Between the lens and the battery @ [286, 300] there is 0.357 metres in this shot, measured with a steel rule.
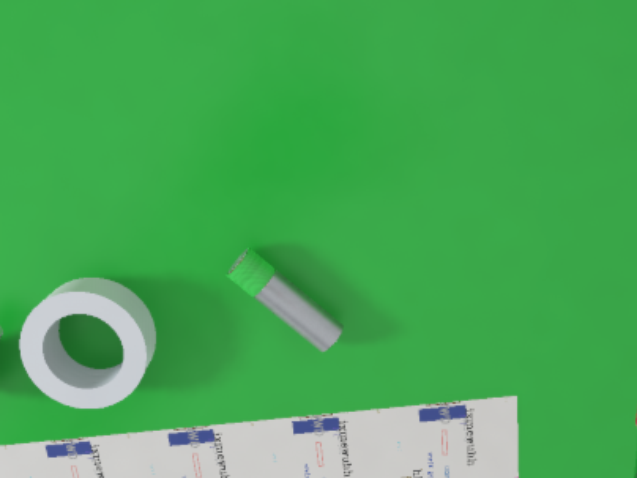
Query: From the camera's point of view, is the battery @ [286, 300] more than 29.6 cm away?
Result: Yes
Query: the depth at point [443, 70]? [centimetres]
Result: 35.1
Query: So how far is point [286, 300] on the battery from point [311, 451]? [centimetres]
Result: 10.3
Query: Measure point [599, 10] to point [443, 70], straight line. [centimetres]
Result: 7.8
